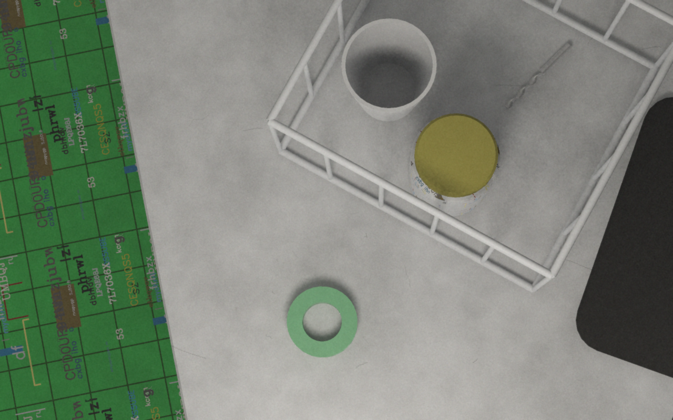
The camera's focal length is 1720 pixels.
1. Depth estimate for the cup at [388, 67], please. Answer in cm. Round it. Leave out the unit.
142
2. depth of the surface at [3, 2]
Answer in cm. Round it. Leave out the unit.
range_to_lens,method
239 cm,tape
239
